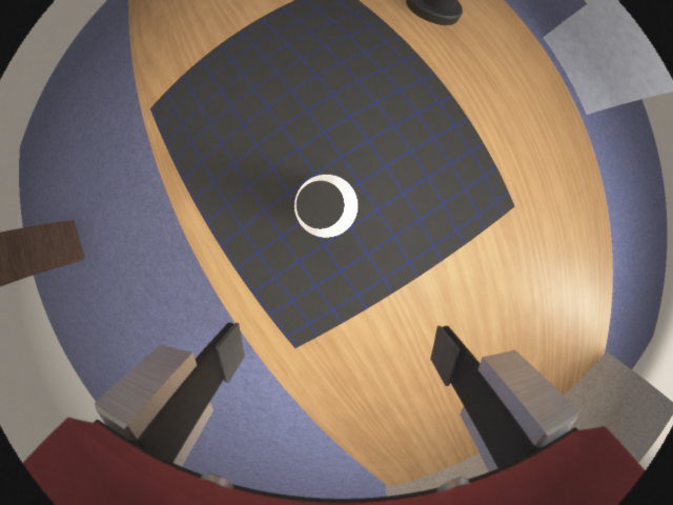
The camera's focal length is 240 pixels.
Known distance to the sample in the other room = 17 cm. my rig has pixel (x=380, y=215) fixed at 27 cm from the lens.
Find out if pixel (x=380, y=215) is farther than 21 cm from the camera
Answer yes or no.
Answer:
yes
